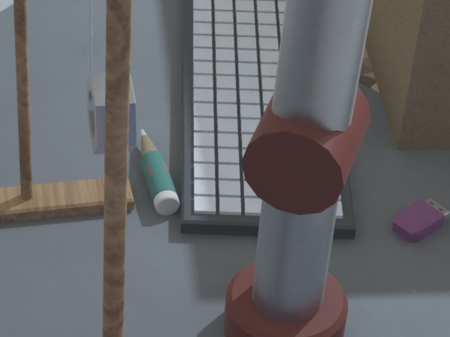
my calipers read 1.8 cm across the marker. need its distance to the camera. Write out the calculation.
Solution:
Actual size = 1.8 cm (from the question)
Edge pixels: (144, 175), (167, 168)
Size in pixels = √((167 − 144)² + (175 − 168)²) = 24 px
Focal length ≈ 1440 px
Depth = focal length × actual size / size in pixels = 1440 × 1.8 / 24 = 108.0 cm
